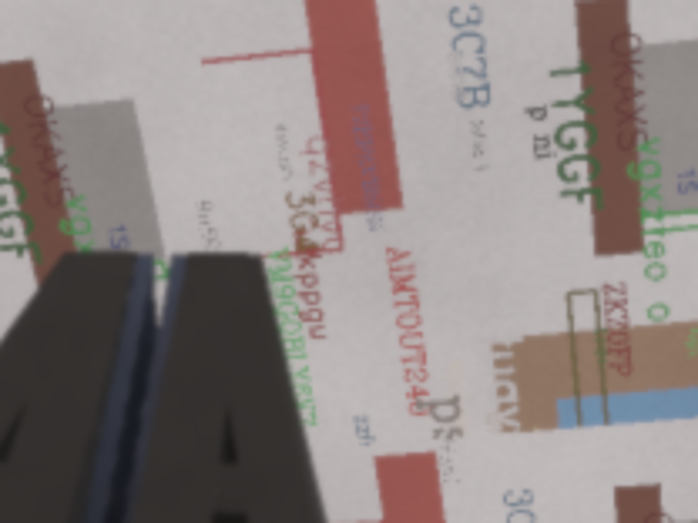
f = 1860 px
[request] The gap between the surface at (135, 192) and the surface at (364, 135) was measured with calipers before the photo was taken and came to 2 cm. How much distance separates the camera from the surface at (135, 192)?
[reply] 15.6 cm.
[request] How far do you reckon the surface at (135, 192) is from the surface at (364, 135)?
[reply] 2 cm.
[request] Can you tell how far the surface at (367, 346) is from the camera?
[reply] 16.3 cm.
